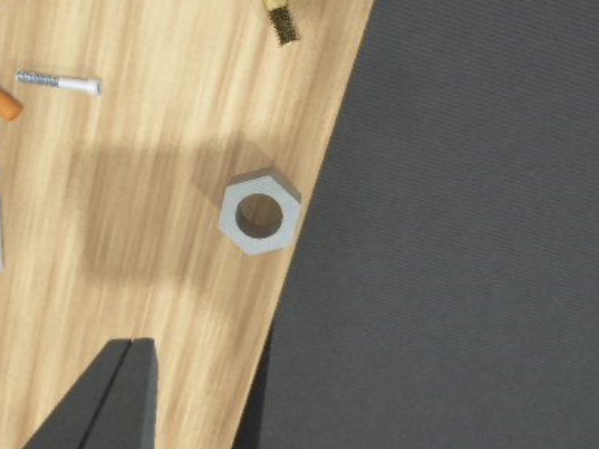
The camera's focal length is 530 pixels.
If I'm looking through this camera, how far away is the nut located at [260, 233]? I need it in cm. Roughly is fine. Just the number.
28

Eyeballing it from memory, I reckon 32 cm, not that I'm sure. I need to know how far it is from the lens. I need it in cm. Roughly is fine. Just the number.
28

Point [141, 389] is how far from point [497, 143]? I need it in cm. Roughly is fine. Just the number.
112

